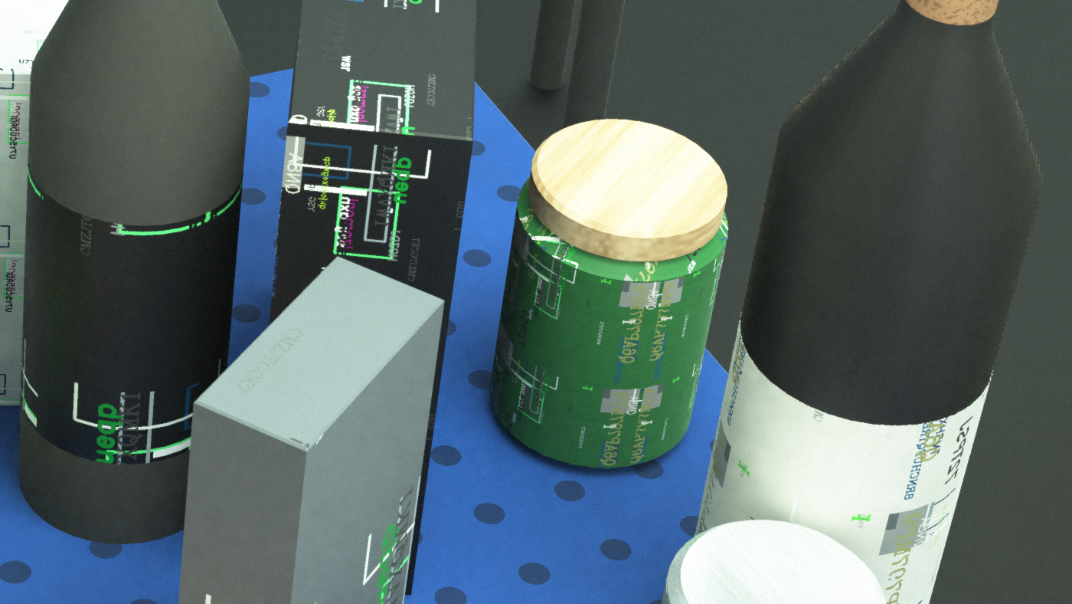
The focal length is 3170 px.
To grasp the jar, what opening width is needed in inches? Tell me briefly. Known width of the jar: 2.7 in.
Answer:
The width across the jar works out to 2.7 in.
